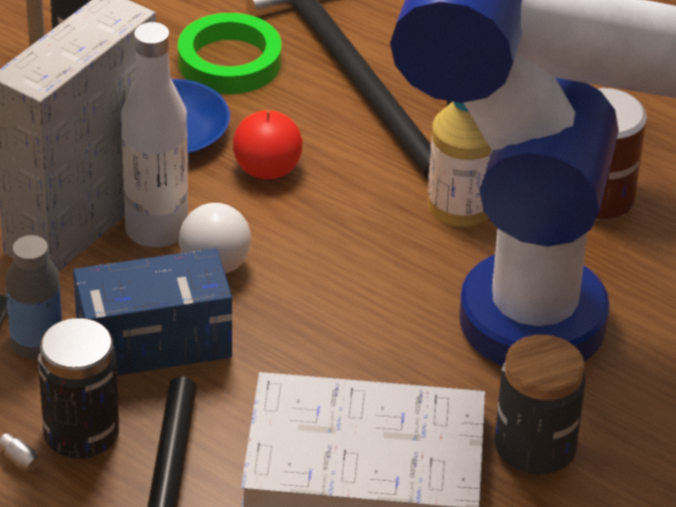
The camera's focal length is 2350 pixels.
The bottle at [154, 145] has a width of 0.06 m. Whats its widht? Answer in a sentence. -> For the bottle at [154, 145], the width is 0.06 m.
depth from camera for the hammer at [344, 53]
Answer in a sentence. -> The camera sees the hammer at [344, 53] at a depth of 2.47 m.
